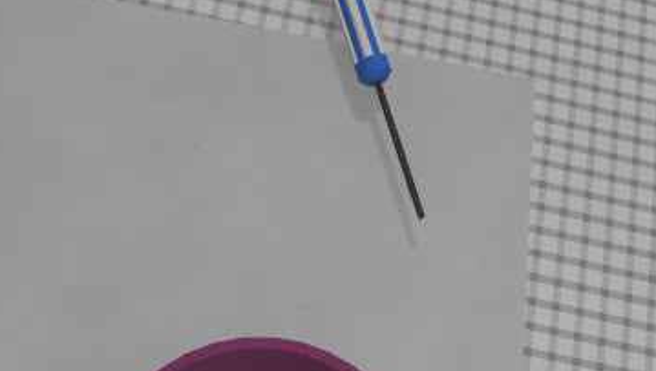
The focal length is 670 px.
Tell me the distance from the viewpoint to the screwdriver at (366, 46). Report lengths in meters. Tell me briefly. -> Approximately 0.303 m.
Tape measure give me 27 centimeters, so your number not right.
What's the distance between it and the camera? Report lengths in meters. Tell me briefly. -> Based on your figure, 0.27 m.
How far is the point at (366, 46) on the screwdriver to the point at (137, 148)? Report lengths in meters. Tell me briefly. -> It comes to 0.099 m.
